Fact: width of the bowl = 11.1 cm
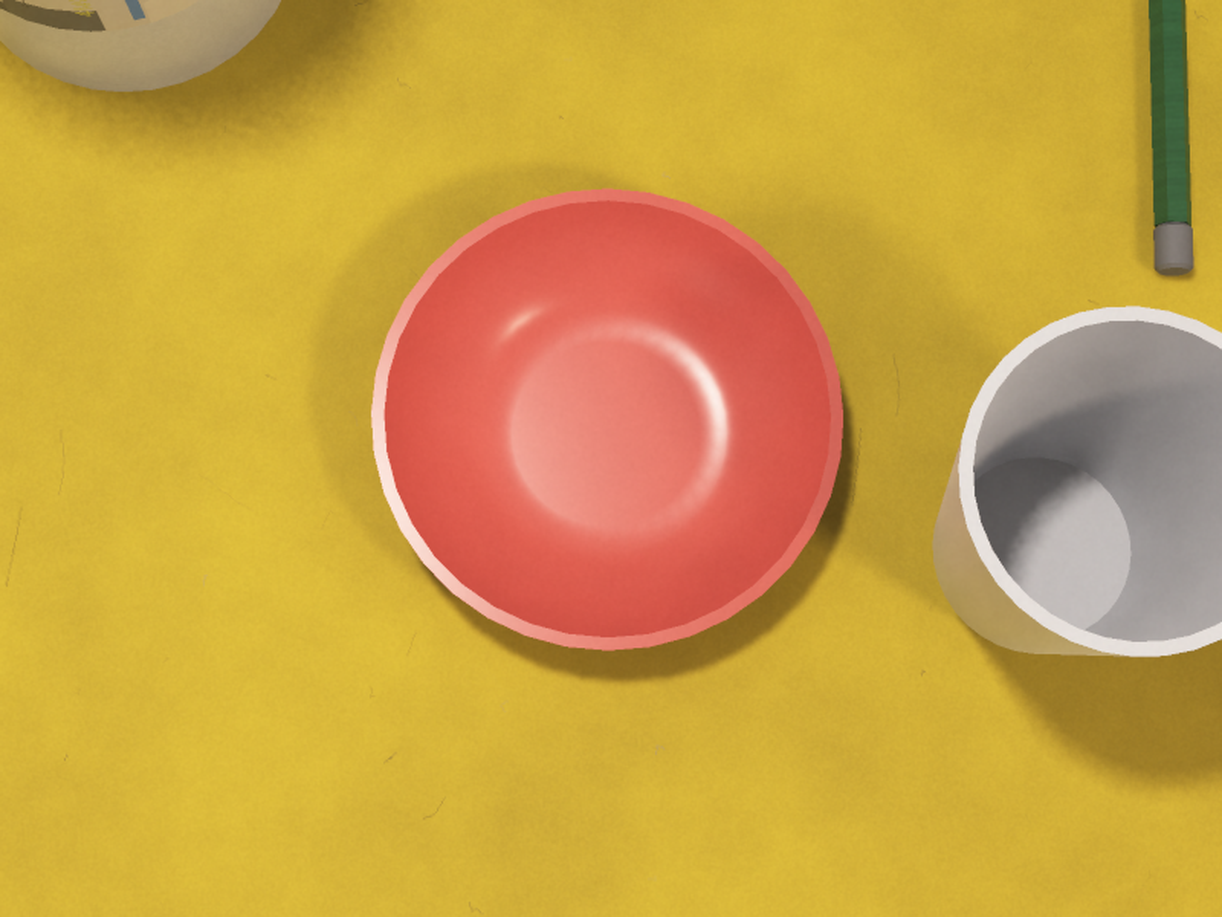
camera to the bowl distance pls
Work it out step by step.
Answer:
Actual span ≈ 11.1 cm (from the question)
Endpoints: (443, 255), (772, 583)
Apparent span = √((772 - 443)² + (583 - 255)²) = 465 px
Focal length ≈ 2210 px
Depth = focal length × actual span / apparent span = 2210 × 11.1 / 465 = 52.8 cm
